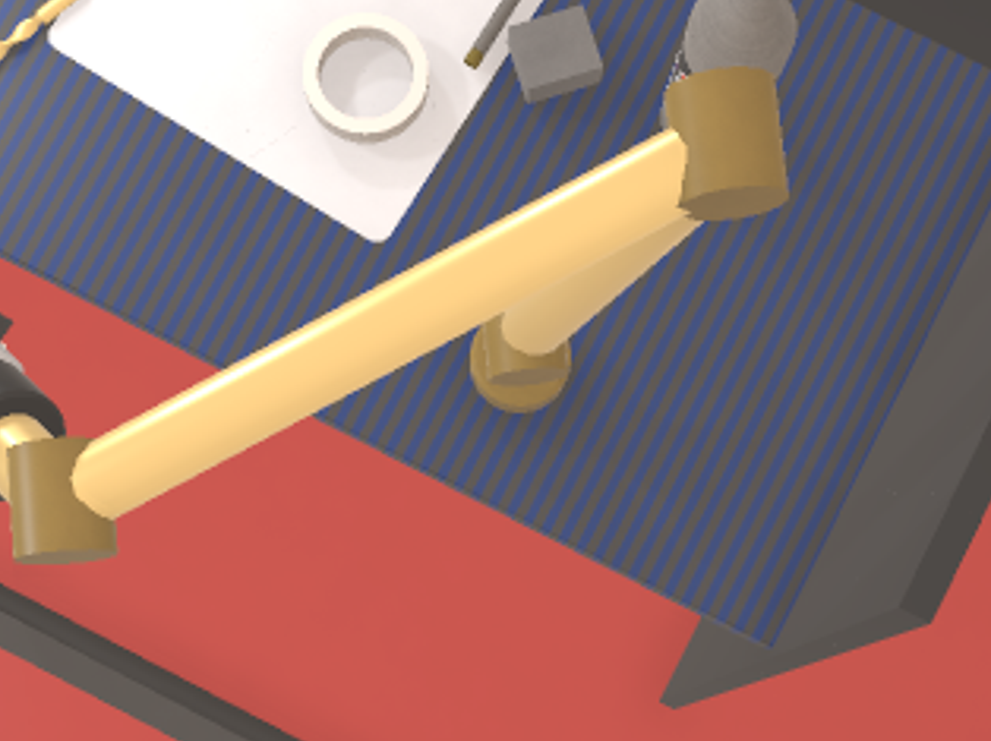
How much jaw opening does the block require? roughly 6 cm
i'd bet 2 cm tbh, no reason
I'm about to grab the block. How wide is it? Something like 6 cm.
